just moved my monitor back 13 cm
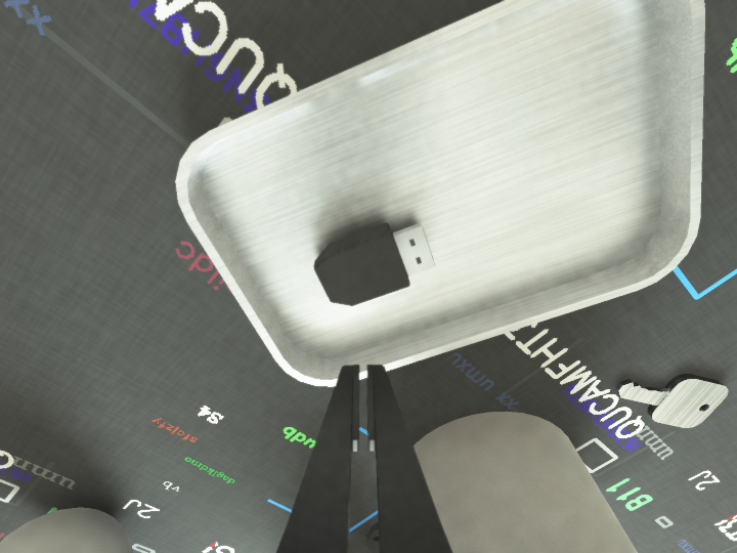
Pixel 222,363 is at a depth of 14.1 cm.
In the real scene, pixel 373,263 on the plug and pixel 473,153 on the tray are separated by 4.2 cm, point to point.
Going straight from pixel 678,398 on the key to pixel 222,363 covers 18 cm.
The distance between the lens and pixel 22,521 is 18 cm.
